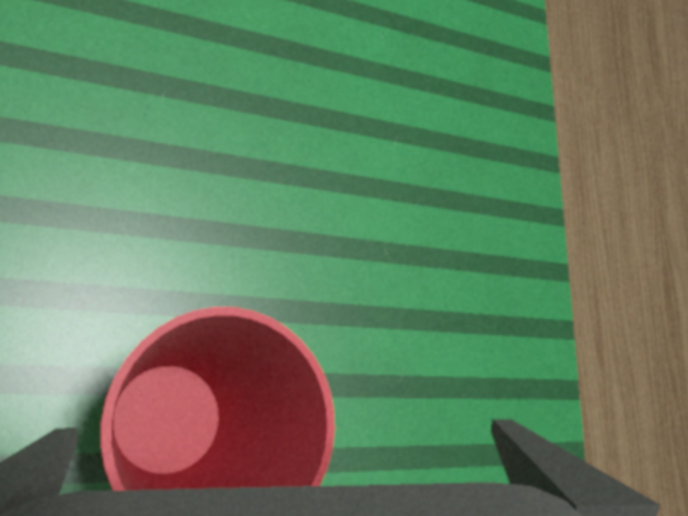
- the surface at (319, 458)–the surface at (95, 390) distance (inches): 5
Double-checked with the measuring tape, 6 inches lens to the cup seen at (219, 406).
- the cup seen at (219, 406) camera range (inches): 6
